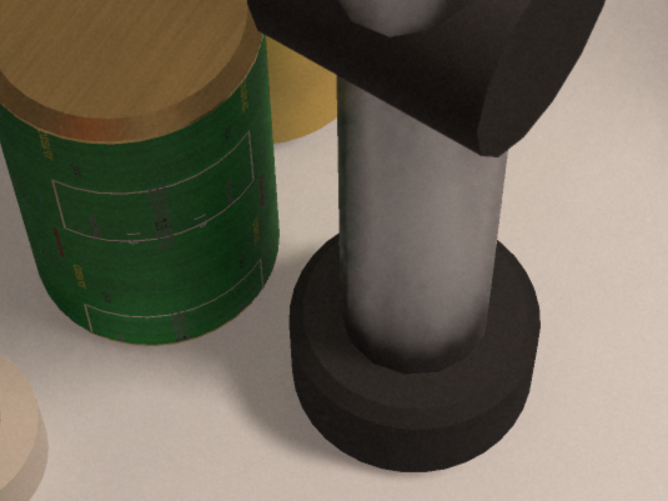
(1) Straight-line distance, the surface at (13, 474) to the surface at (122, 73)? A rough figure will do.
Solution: The segment joining the surface at (13, 474) and the surface at (122, 73) has a length of 12 centimeters.
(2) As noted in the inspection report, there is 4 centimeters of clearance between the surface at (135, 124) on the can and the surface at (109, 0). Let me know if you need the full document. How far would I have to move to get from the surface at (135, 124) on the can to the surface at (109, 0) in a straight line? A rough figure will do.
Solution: The vector from the surface at (135, 124) on the can to the surface at (109, 0) has a length of 4 centimeters.
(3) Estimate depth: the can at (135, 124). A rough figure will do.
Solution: The depth at the can at (135, 124) is 44 centimeters.
